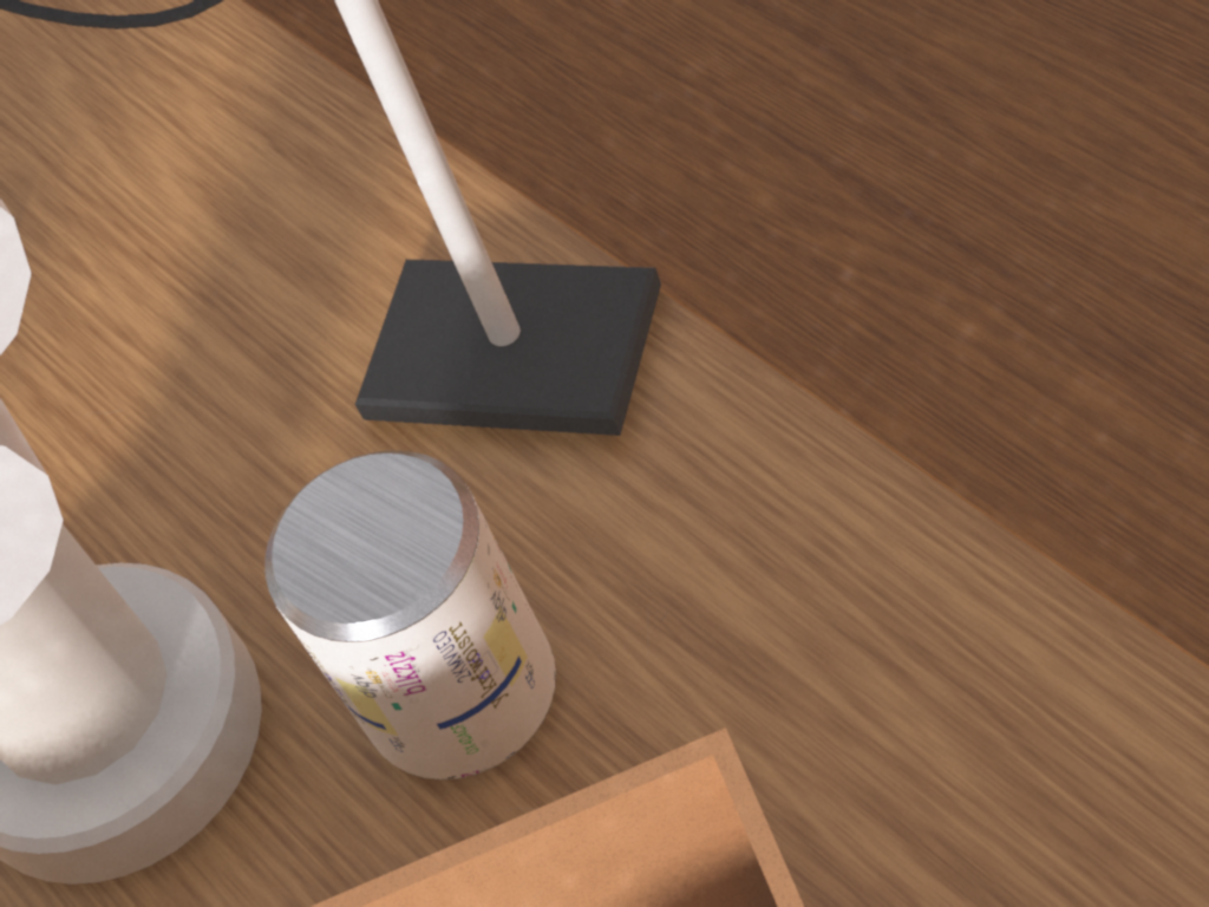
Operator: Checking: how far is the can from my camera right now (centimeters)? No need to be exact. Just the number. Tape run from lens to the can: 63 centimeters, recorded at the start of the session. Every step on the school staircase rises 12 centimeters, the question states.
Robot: 63
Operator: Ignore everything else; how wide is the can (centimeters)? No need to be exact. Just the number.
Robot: 7
